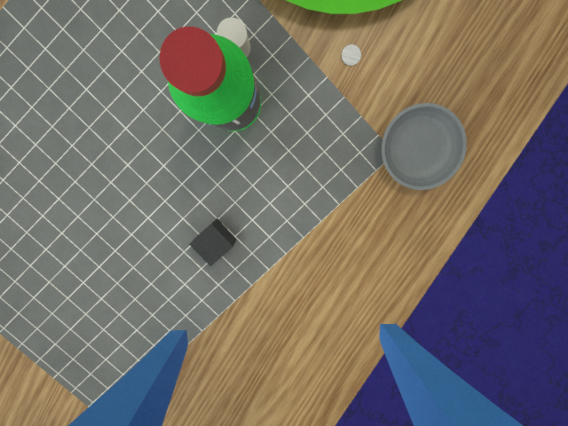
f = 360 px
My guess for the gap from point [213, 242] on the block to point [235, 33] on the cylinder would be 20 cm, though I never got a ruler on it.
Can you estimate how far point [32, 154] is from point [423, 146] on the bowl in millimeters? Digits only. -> 367
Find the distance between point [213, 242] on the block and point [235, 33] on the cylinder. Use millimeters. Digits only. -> 176
